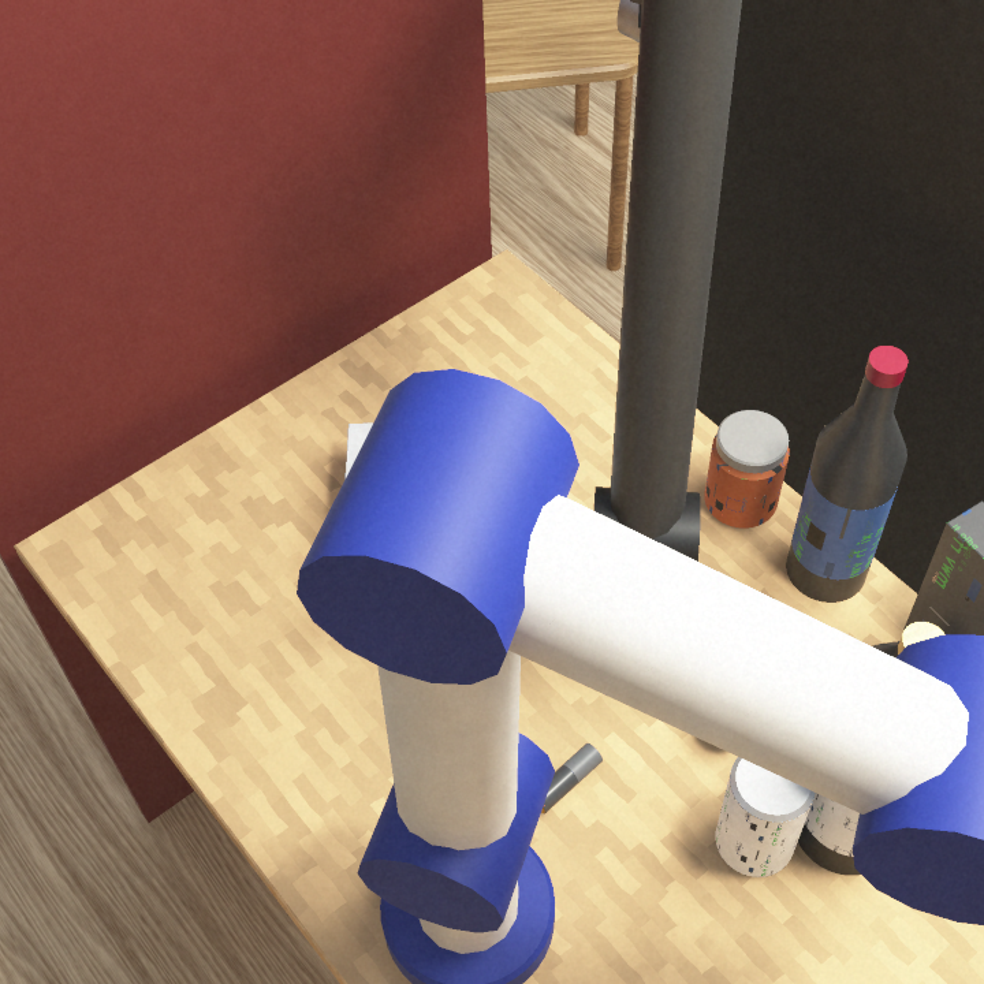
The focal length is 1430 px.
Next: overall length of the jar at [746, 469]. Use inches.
About 4.5 inches.

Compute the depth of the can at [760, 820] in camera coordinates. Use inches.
About 43.1 inches.

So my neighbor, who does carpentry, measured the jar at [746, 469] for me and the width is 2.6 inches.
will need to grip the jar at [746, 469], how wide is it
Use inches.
2.6 inches.

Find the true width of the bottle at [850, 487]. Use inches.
About 2.8 inches.

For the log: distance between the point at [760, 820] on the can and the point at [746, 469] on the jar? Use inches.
About 13.3 inches.

